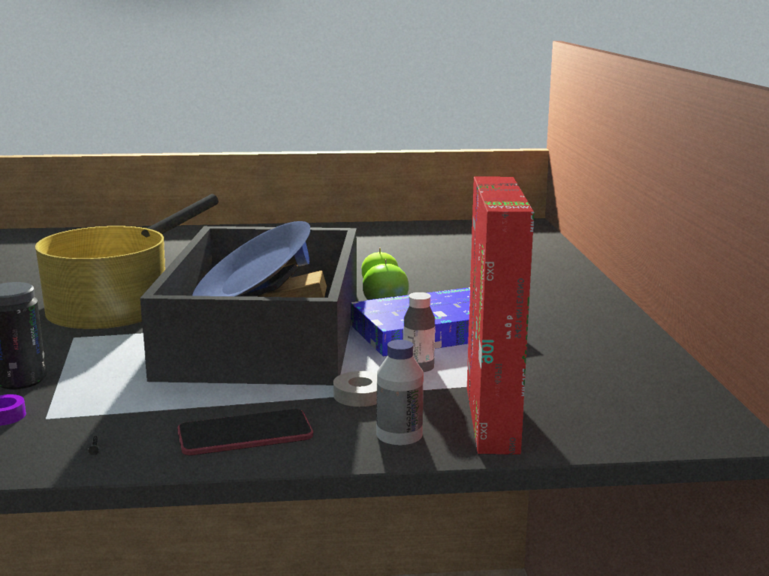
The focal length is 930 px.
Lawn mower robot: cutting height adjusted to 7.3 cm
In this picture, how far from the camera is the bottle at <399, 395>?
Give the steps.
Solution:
Physical size ≈ 12.3 cm
Endpoints: (400, 340), (400, 444)
Size in pixels = 444 - 340 = 104 px
Distance = focal length * physical size / size in pixels = 930 * 12.3 / 104 = 110.0 cm
